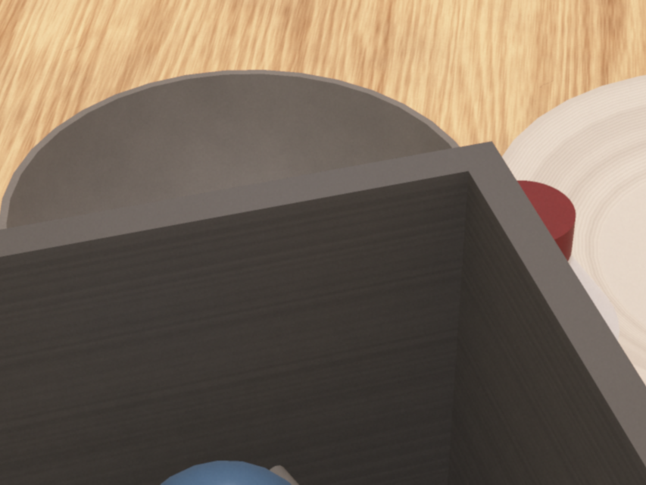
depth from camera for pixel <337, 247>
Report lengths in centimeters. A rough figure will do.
42
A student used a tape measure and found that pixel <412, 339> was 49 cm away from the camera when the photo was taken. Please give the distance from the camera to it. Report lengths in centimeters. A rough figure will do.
49
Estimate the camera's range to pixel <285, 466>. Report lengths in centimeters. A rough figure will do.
51
